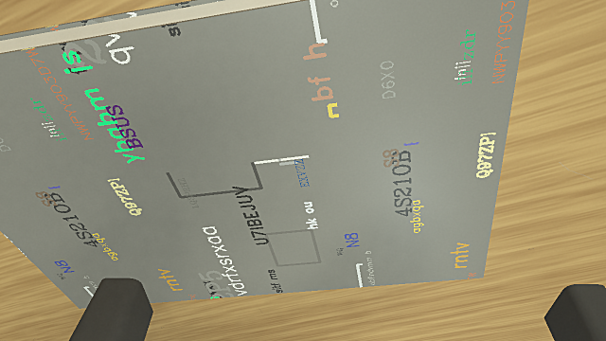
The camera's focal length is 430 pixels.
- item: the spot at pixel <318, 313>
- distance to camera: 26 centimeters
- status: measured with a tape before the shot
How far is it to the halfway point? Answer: 13 centimeters.
